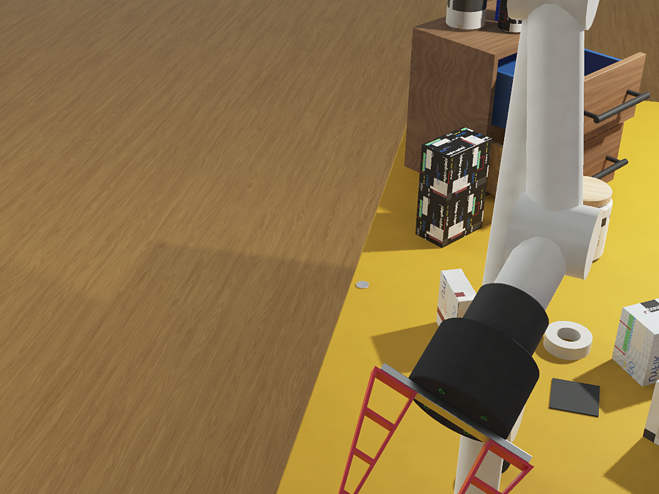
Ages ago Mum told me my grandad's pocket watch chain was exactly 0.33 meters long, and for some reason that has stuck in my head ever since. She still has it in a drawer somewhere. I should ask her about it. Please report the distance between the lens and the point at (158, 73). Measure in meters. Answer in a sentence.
It's about 4.47 meters away.
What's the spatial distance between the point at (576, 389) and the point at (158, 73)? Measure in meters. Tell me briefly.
Approximately 3.54 meters.
